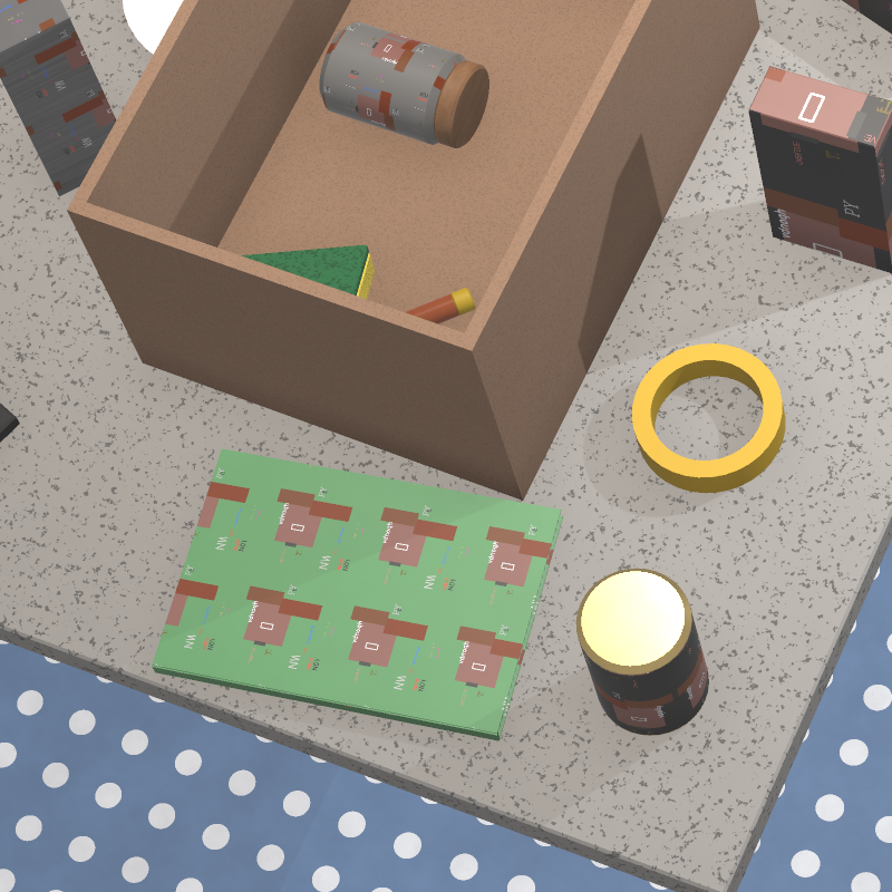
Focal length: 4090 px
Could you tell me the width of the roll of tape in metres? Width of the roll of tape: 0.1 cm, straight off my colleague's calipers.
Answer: I think there's been a mix-up: it looks like 0.1 meters, not 0.1 cm.
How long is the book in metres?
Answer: About 0.25 meters.
